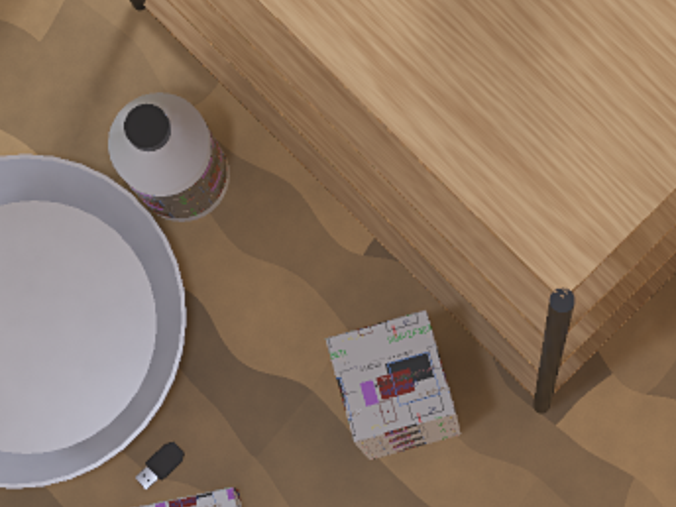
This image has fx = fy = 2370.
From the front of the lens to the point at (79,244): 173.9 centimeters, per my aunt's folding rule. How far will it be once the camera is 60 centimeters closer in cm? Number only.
113.9

